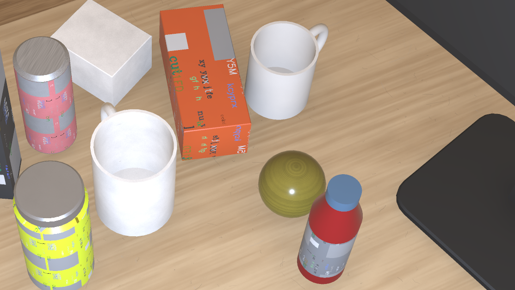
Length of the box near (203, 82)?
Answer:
16.4 centimeters
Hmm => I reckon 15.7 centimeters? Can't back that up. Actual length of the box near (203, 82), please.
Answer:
16.4 centimeters
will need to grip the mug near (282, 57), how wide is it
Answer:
6.8 centimeters
